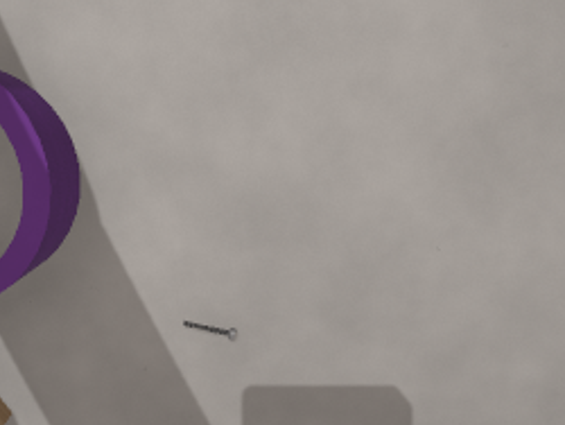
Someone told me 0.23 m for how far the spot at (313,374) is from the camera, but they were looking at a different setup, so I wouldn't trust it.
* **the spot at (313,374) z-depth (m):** 0.26
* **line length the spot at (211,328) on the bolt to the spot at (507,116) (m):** 0.16
